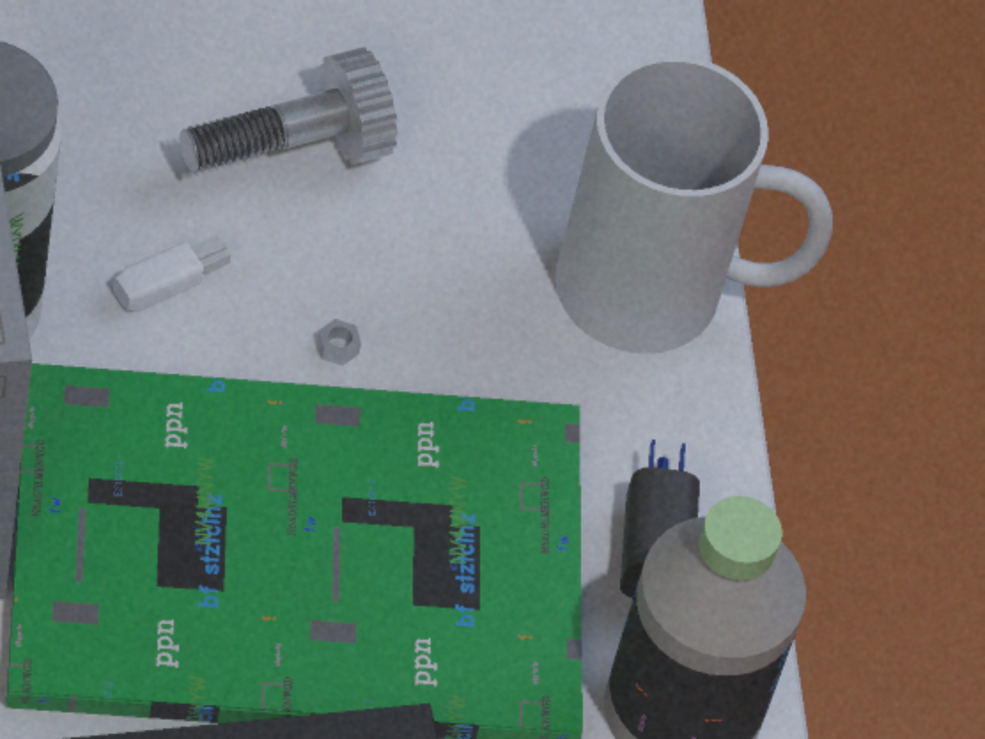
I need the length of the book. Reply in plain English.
The span of the book along its longest direction is 23 centimetres.
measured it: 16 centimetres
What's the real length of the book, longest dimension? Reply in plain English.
The span of the book along its longest direction is 16 centimetres.
